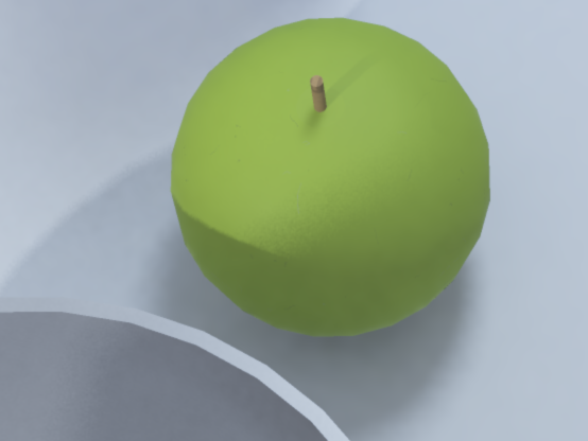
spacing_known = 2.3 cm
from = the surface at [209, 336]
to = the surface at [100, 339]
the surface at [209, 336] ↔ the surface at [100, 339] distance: 2.3 cm
